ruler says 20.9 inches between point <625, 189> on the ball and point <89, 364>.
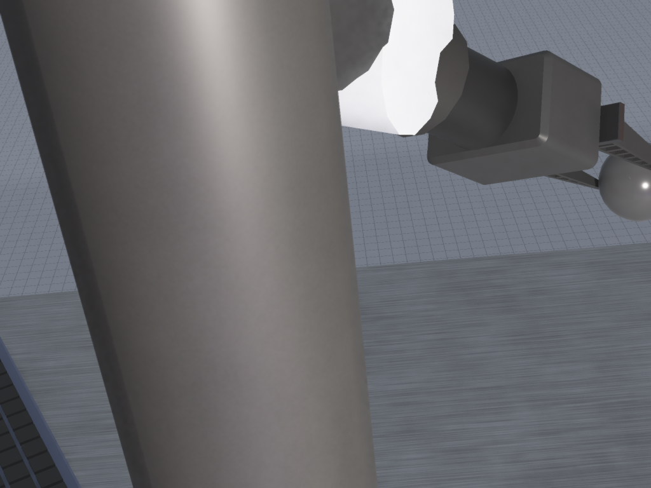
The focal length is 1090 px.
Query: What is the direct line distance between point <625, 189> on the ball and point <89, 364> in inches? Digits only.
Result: 20.9
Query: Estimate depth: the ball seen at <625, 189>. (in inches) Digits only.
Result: 33.6
